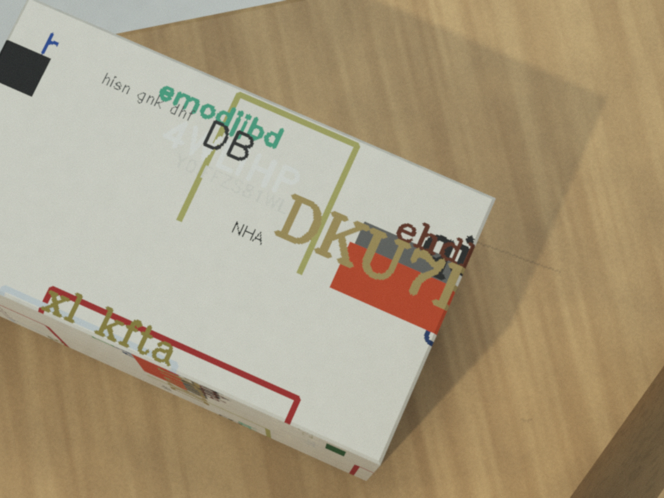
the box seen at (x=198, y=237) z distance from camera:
37.1cm
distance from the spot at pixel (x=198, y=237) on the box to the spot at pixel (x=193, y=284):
1.2cm
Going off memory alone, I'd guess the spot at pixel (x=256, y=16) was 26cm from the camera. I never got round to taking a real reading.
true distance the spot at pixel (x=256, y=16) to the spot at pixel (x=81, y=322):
13.1cm
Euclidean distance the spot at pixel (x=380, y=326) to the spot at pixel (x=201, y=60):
12.4cm
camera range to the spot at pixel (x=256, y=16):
45.7cm
